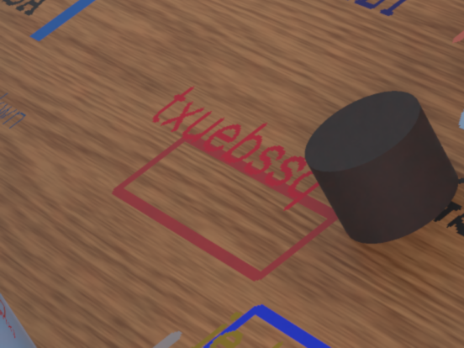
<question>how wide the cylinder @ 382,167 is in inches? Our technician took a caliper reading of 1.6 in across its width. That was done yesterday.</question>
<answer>1.6 in</answer>
